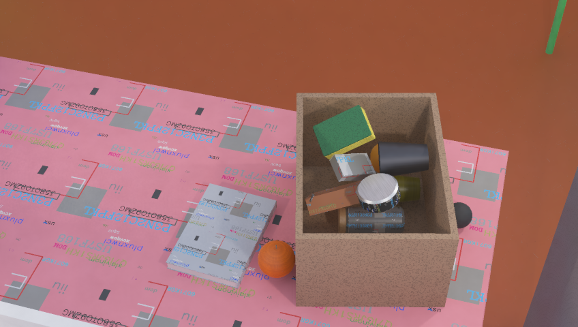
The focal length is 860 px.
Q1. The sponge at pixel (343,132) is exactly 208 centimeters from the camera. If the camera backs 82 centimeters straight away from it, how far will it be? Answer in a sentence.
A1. That would be 290 centimeters.

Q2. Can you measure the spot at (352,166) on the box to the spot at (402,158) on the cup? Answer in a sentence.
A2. A string stretched from the spot at (352,166) on the box to the spot at (402,158) on the cup would measure 13 centimeters.

